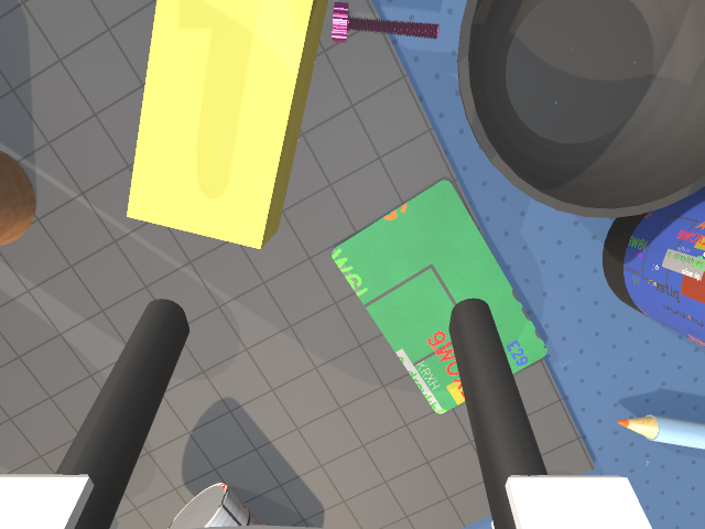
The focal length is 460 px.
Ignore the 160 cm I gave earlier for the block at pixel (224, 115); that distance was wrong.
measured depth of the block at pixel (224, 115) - 13.4 cm
